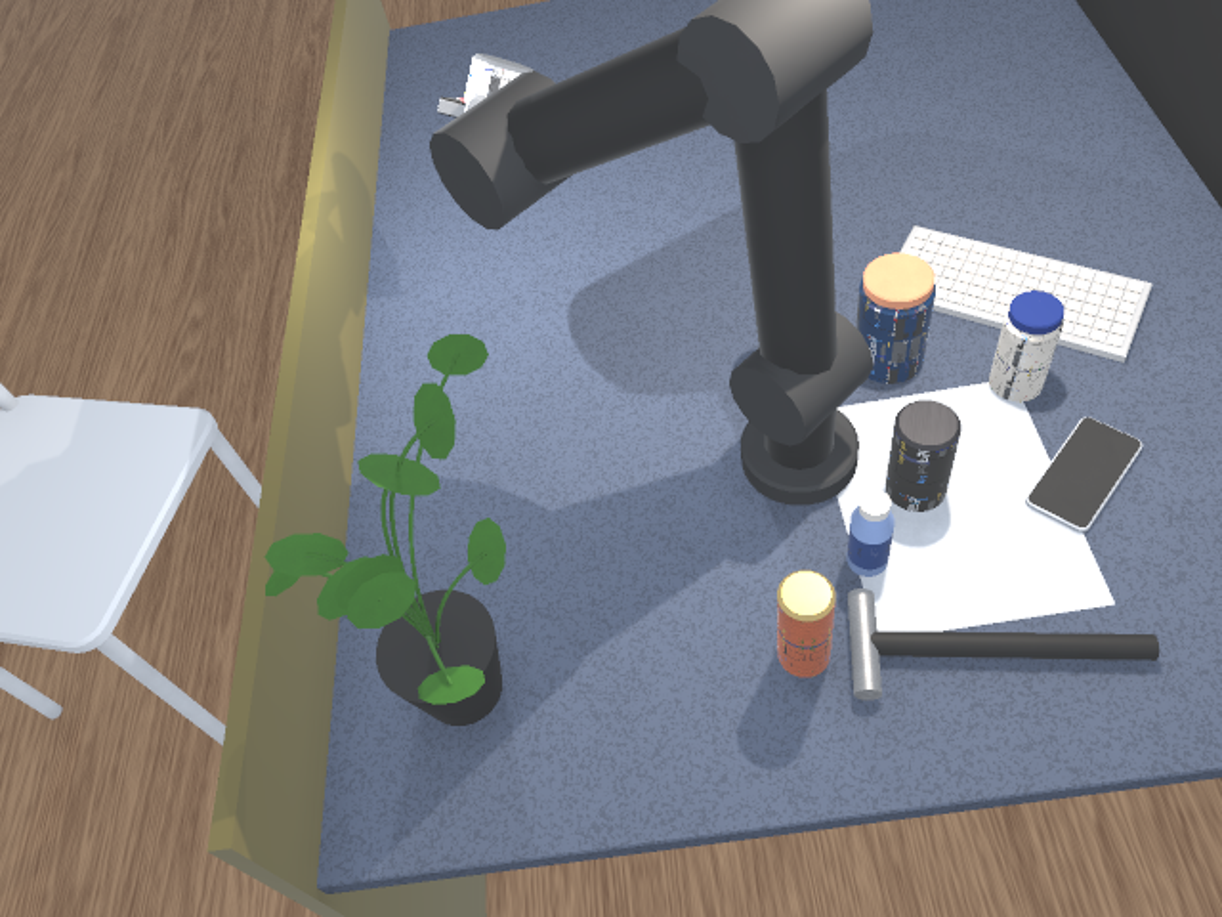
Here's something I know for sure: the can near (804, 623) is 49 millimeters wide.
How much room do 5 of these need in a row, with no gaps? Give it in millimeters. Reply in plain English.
Going by the figure you gave, it's 245 millimeters.

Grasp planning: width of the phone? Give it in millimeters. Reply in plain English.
The true width of the phone is 69 millimeters.

